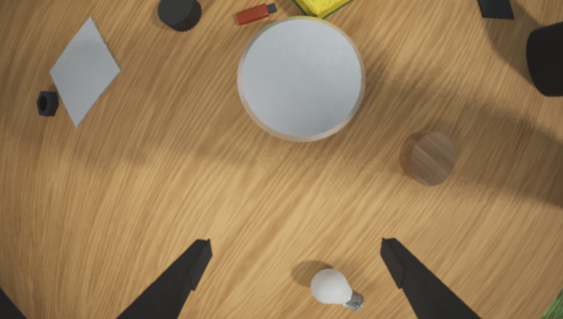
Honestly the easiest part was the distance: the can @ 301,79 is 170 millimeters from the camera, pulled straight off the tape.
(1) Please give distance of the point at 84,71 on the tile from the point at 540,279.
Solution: Roughly 657 millimeters.
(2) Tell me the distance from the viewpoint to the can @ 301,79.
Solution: 170 millimeters.
